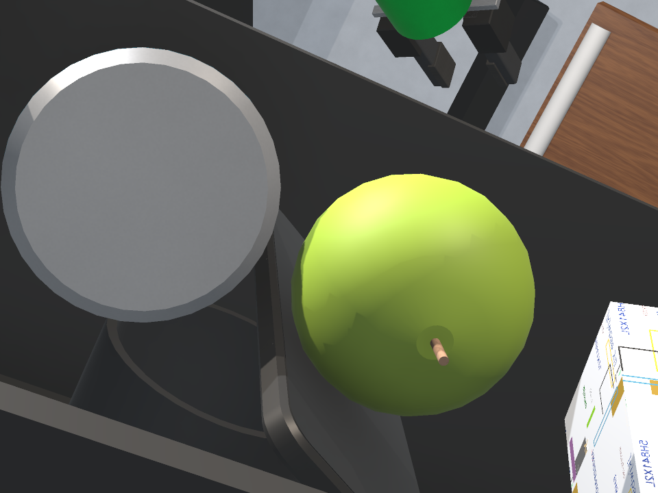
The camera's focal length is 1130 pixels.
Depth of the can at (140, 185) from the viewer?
11.7 inches.
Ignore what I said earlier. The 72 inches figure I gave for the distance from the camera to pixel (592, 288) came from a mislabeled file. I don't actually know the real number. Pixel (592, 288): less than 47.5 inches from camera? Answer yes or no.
Yes.
